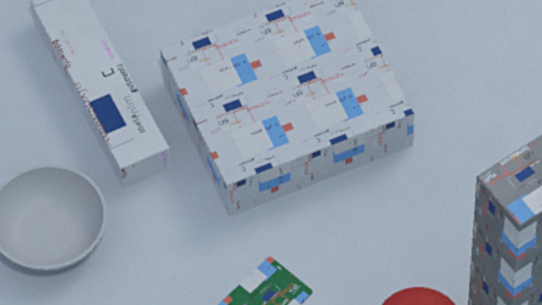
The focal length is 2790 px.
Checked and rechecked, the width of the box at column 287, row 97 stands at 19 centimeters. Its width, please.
19 centimeters
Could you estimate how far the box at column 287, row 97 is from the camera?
251 centimeters
